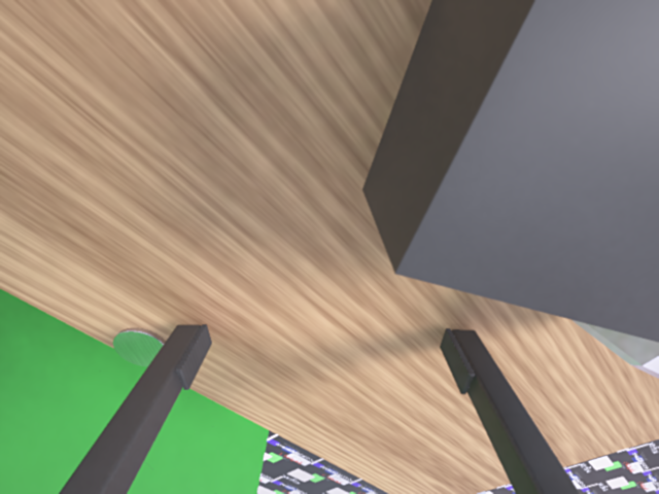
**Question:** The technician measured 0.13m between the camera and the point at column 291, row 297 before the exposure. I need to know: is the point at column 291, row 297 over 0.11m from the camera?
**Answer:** yes

